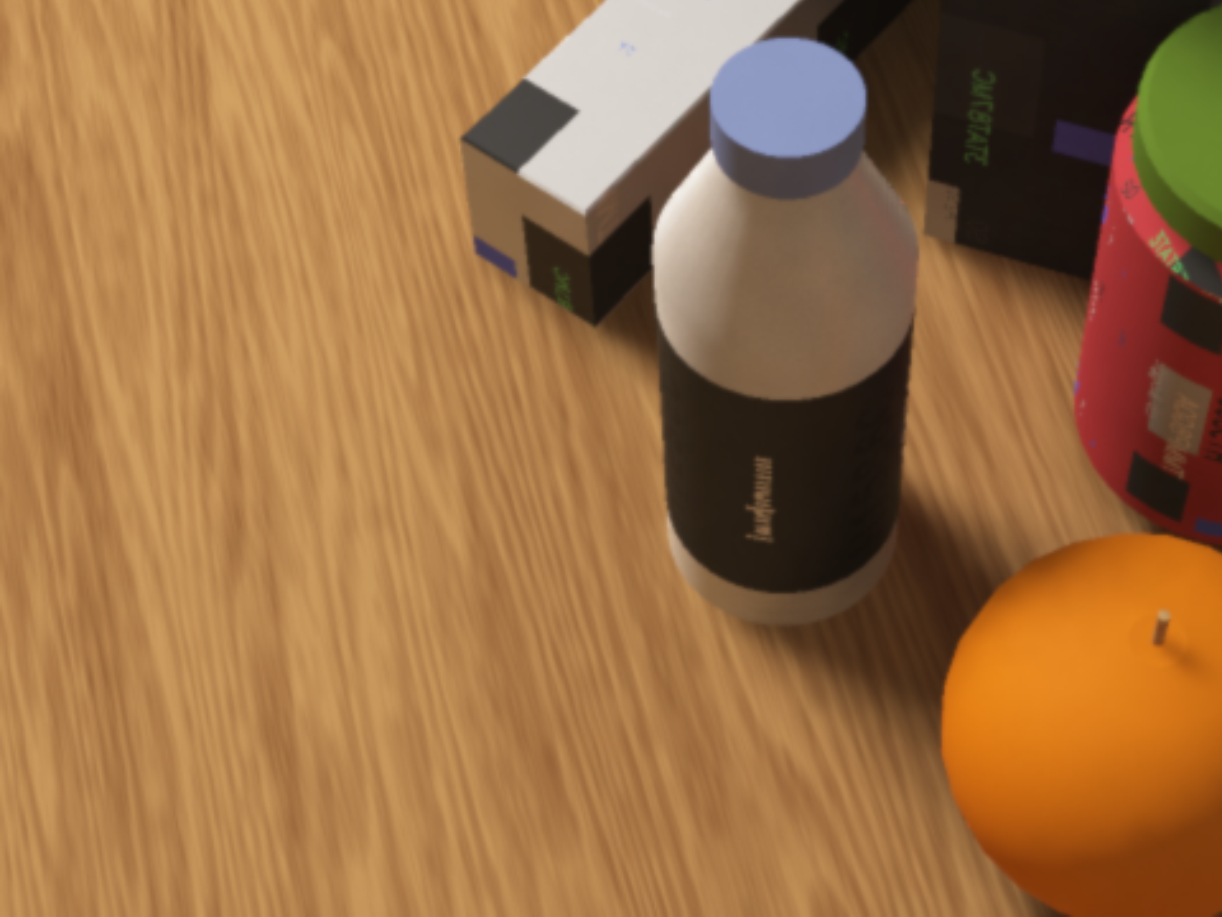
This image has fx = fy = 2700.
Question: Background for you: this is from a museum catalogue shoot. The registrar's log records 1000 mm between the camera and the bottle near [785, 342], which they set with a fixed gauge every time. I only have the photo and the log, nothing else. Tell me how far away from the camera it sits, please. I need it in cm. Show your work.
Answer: Distance = 100.0 cm (your figure)
There's nothing to calculate: the depth is 100.0 cm.
